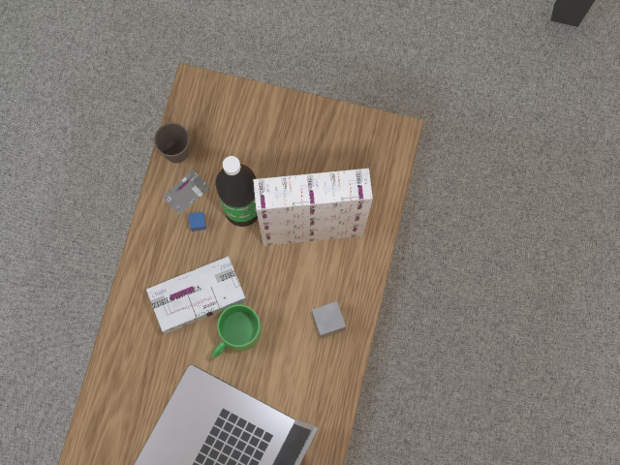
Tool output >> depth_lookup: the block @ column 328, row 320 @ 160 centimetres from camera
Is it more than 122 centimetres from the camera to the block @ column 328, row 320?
Yep

